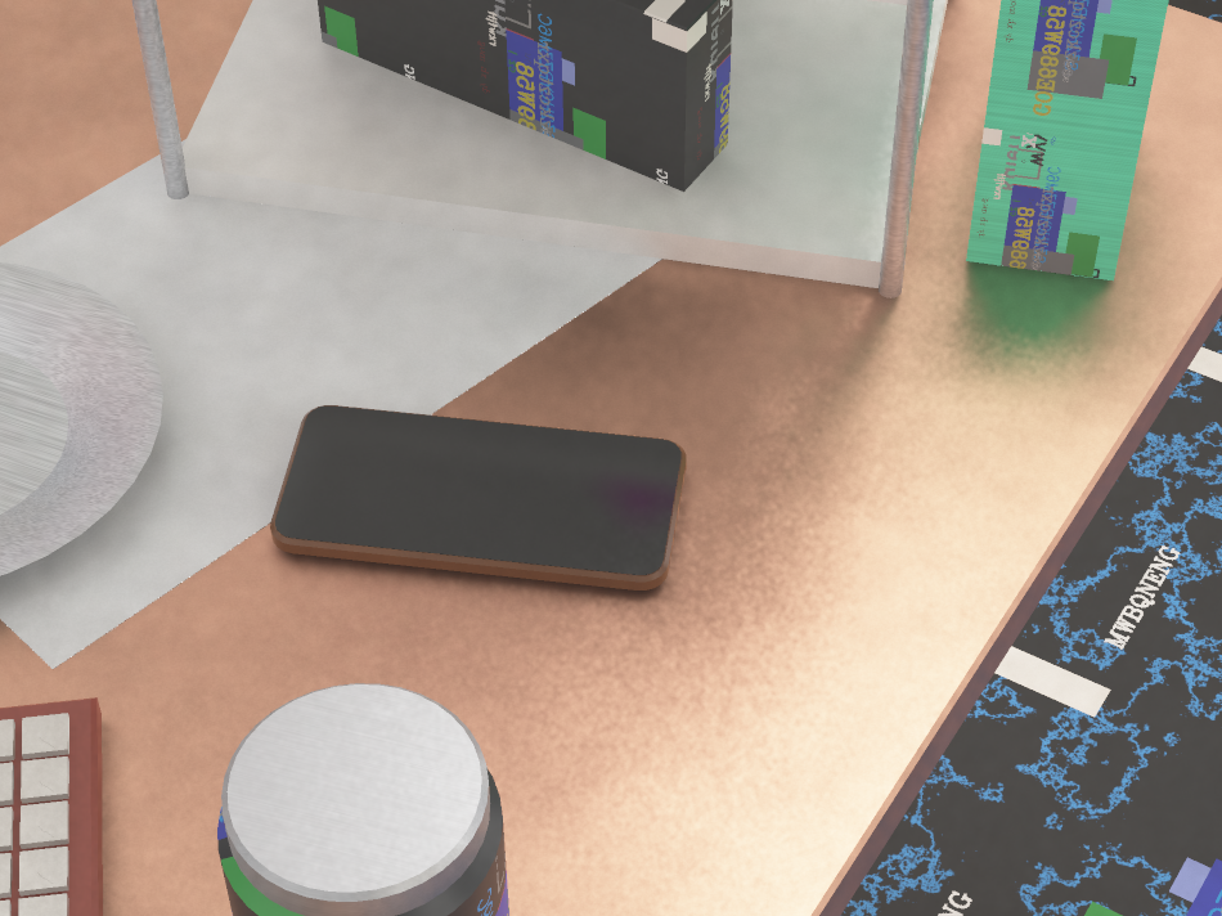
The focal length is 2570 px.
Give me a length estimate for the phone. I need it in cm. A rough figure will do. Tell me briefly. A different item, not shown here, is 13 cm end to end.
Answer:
around 15 cm
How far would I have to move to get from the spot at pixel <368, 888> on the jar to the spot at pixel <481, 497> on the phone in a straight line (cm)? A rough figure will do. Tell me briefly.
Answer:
27 cm
